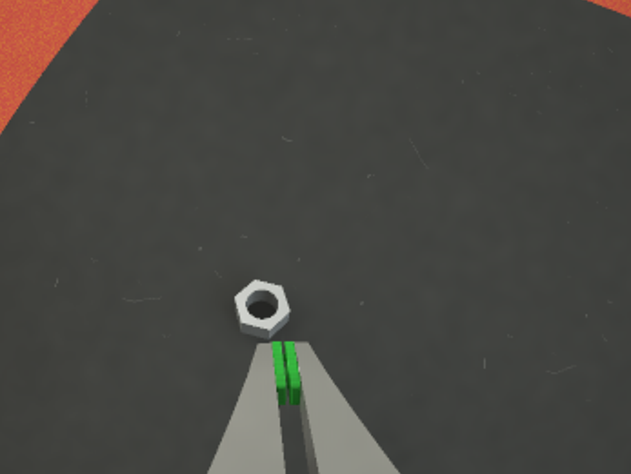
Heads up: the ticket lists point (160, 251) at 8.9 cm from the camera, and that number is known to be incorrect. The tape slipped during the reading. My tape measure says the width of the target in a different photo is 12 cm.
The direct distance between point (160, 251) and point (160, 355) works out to 4.8 cm.
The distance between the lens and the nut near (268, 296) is 20.2 cm.
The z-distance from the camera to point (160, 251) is 21.2 cm.
